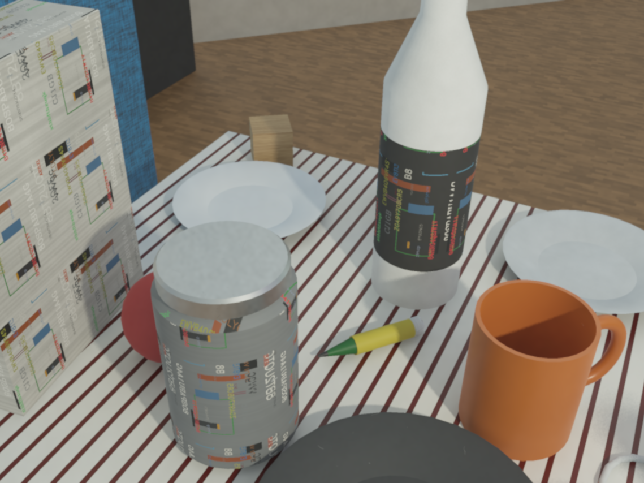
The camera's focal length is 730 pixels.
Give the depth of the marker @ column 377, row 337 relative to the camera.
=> Roughly 56.4 centimetres.
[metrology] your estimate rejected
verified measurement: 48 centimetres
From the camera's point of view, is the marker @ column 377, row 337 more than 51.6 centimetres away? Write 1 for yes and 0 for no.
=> 0
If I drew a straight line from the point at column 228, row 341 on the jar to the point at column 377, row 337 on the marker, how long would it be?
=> Roughly 15.6 centimetres.
